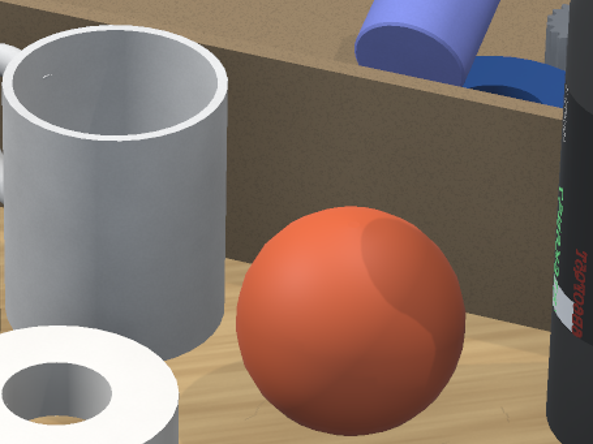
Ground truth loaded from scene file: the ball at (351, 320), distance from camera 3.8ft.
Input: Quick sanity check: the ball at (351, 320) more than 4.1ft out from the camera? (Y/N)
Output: N
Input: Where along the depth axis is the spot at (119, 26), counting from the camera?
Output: 4ft
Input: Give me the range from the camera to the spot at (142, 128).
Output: 4.1ft
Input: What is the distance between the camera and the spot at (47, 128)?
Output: 3.9ft
